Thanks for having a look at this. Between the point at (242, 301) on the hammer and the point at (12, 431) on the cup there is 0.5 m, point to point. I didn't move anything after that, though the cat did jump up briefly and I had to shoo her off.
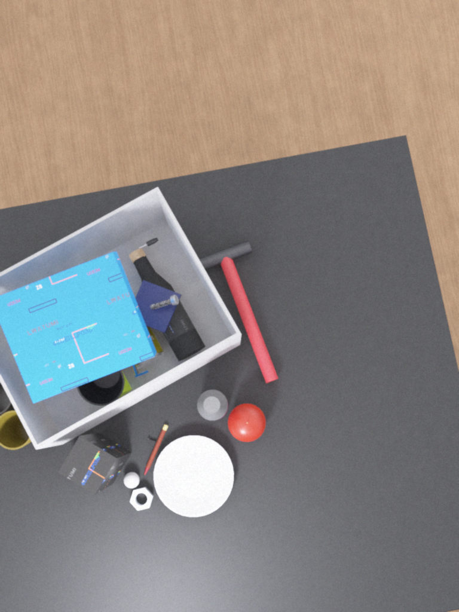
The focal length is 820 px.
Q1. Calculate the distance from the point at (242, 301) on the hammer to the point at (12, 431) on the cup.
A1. 0.5 m

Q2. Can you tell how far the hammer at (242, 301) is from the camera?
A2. 1.57 m

